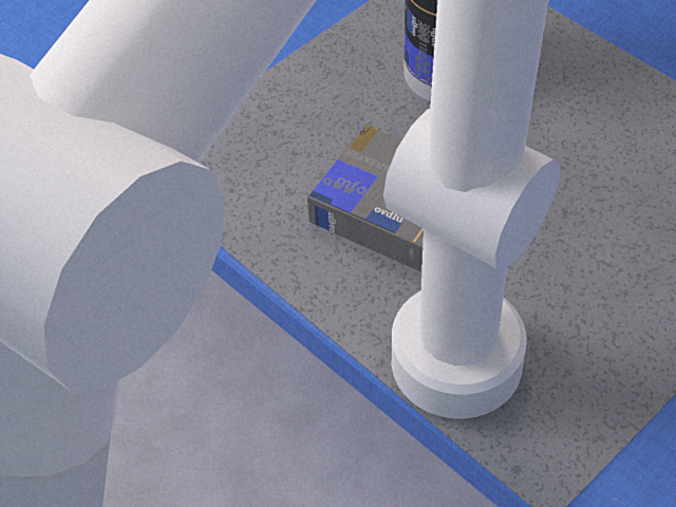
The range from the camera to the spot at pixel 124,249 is 26 cm.
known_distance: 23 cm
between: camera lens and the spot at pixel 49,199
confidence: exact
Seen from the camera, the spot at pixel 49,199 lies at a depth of 23 cm.
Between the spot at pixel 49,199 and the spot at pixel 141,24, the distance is 5 cm.
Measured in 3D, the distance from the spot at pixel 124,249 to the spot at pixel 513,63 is 25 cm.
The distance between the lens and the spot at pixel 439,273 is 56 cm.
